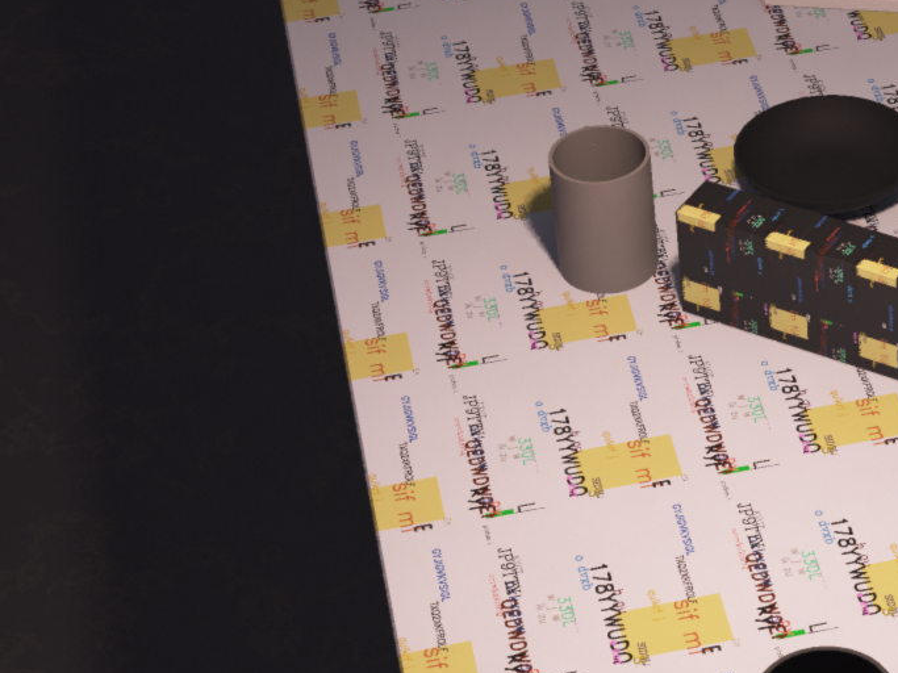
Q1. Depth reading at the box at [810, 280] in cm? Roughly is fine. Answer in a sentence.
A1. The box at [810, 280] is at a depth of 201 centimetres.

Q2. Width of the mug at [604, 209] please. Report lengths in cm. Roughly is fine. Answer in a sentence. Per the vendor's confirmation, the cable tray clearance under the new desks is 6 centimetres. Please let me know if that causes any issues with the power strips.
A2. The mug at [604, 209] has a width of 7 centimetres.

